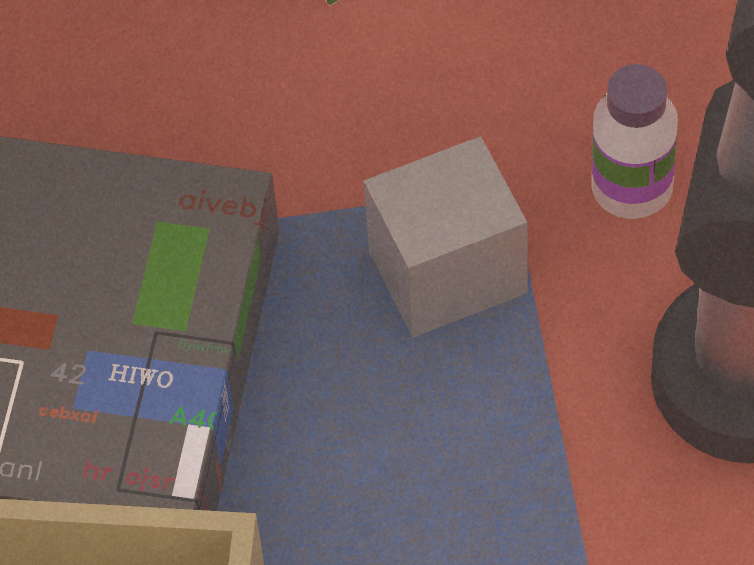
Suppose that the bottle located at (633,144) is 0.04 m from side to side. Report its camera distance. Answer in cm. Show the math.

Real size ≈ 4.0 cm, as given
Opposite edges: (593, 140), (675, 143)
Size in the image = √((675 - 593)² + (143 - 140)²) = 82 px
Focal length ≈ 3310 px
Distance from the camera = focal length · real size / size in the image = 3310 · 4.0 / 82 = 161.5 cm
